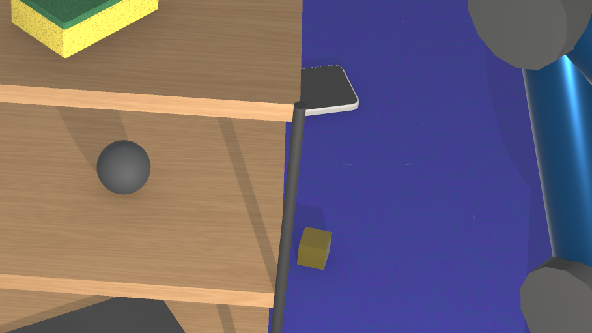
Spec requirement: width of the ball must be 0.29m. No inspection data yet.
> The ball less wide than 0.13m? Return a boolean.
True
